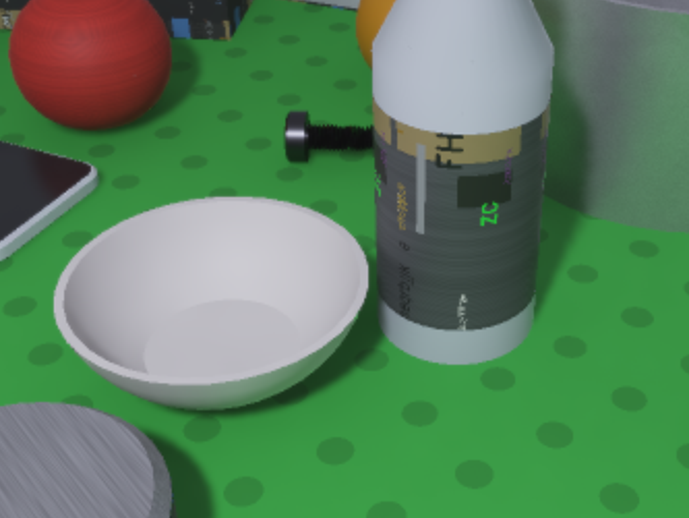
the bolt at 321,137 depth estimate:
48.3 centimetres.
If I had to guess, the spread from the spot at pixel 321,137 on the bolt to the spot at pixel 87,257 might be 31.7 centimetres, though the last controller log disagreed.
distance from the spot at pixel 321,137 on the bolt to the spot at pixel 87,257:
13.5 centimetres.
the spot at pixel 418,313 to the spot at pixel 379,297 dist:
2.3 centimetres.
